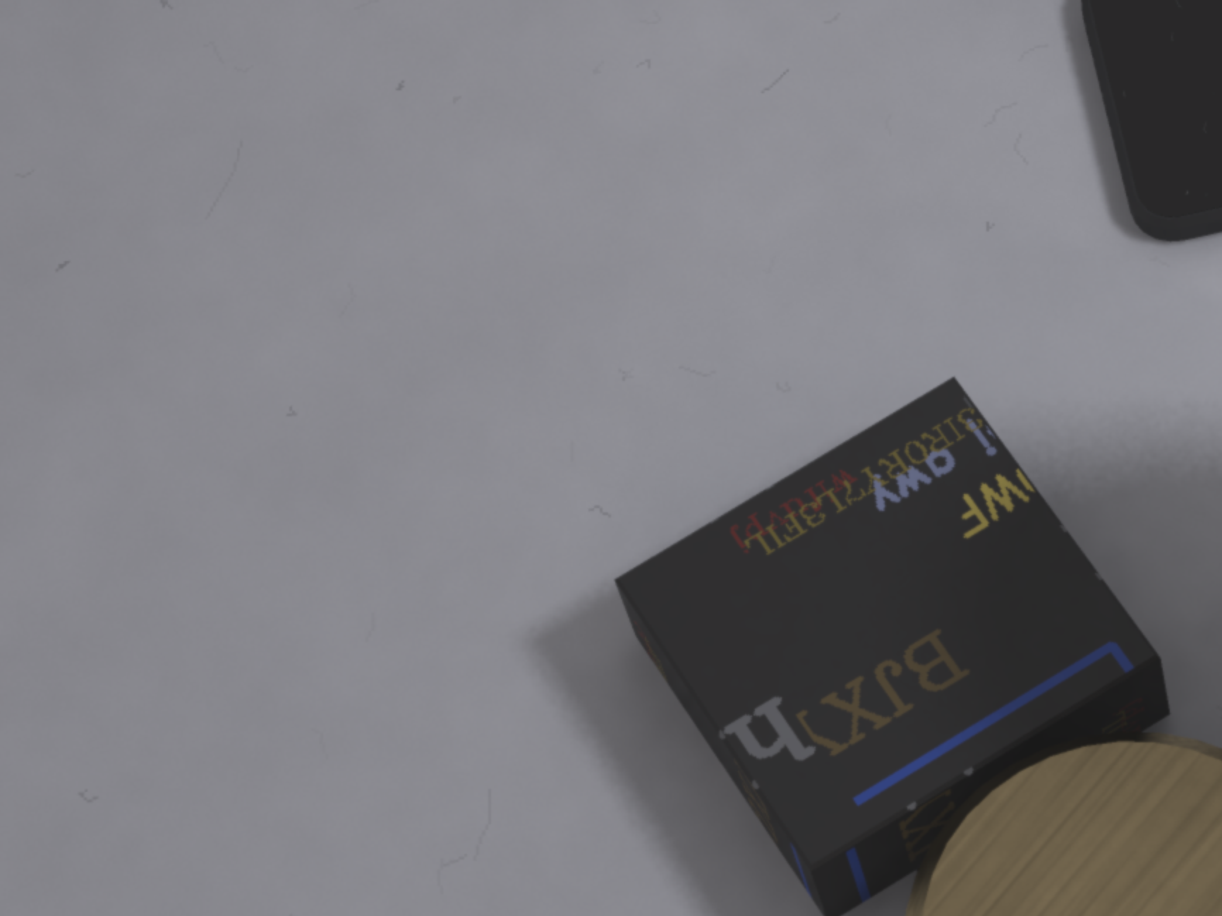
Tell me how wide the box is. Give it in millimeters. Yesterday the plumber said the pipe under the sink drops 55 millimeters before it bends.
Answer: 82
